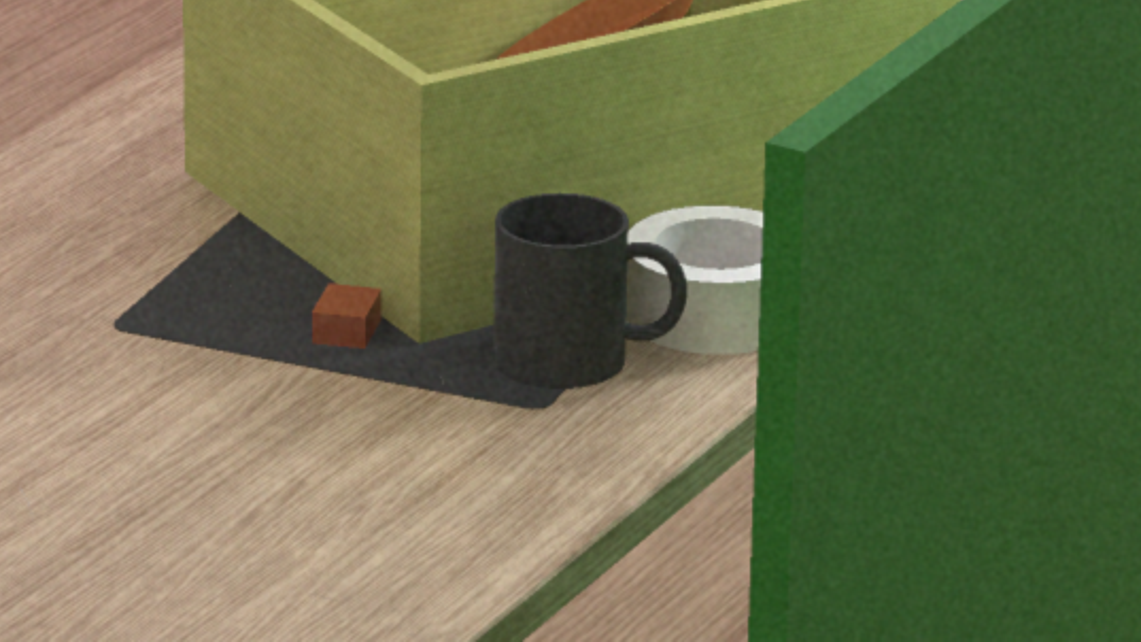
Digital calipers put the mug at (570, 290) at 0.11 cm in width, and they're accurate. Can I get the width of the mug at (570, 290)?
I think there's been a mix-up: it looks like 0.11 meters, not 0.11 cm.
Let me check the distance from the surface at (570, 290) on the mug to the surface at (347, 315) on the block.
Roughly 0.15 meters.
